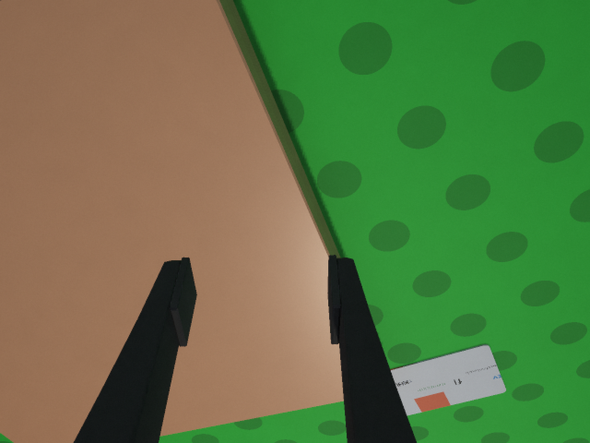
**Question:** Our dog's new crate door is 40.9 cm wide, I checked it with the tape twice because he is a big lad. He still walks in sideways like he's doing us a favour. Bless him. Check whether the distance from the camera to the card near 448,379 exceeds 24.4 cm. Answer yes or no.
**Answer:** yes

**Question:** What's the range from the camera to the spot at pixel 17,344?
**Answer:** 27.3 cm

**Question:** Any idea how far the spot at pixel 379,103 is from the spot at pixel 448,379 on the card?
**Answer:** 19.9 cm

